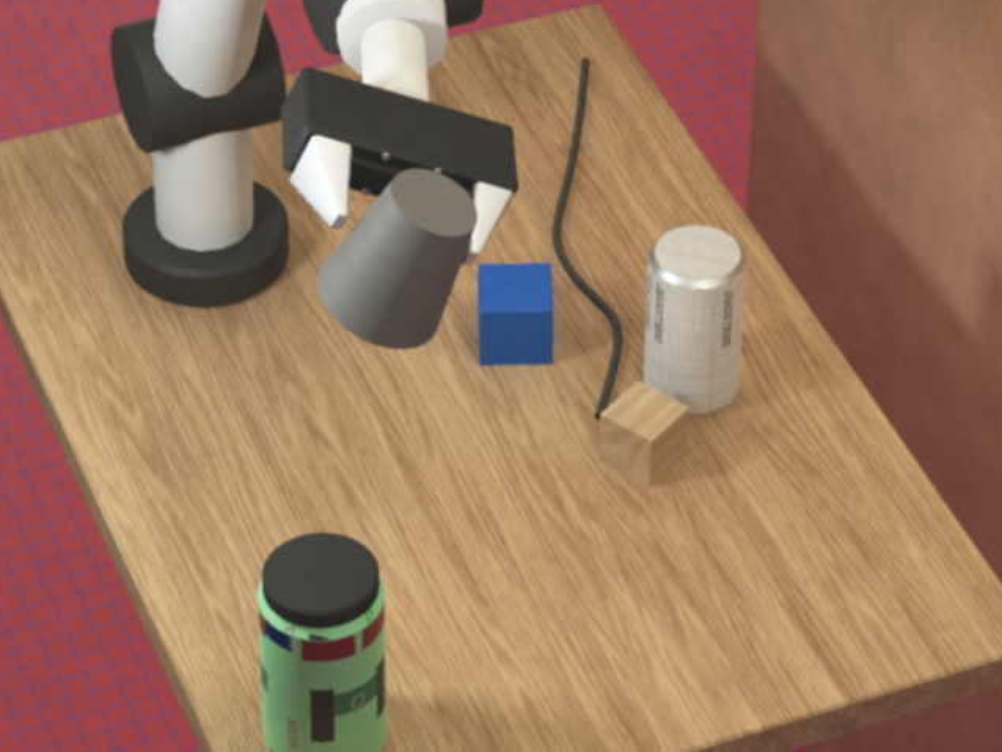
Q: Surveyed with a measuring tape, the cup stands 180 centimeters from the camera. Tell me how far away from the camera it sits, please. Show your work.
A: Distance from the camera ≈ 180.0 cm (as stated)
Answer: 180.0 cm
